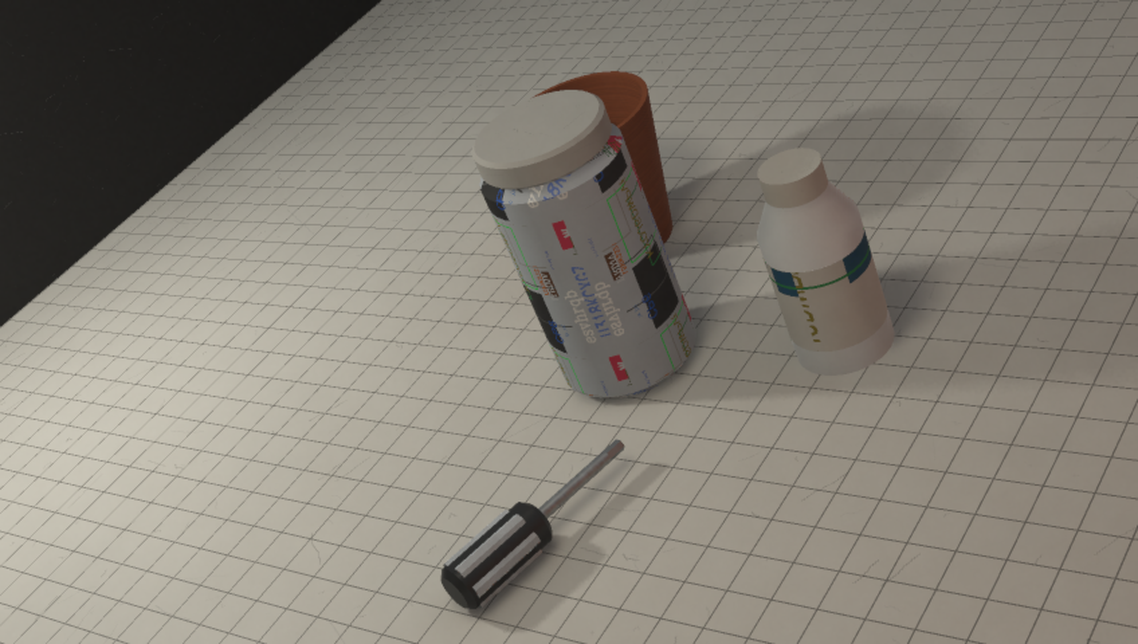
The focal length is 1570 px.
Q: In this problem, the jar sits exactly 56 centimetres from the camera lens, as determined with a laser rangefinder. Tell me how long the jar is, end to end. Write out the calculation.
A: Depth ≈ 56.0 cm (your figure)
Edge pixels: (526, 101), (642, 390)
Size in the image = √((642 − 526)² + (390 − 101)²) = 311 px
Real size = depth × size in the image / focal length = 56.0 × 311 / 1570 = 11.1 cm
